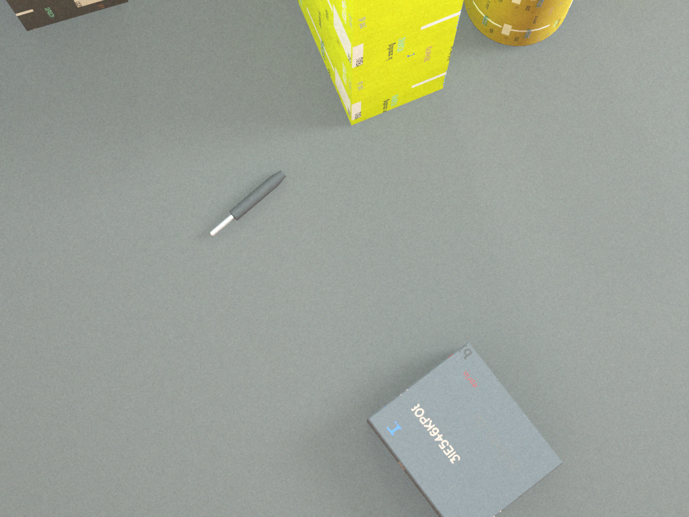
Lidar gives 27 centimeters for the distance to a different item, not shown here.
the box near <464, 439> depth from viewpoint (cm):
76
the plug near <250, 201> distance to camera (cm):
81
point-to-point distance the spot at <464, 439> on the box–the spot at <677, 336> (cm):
15
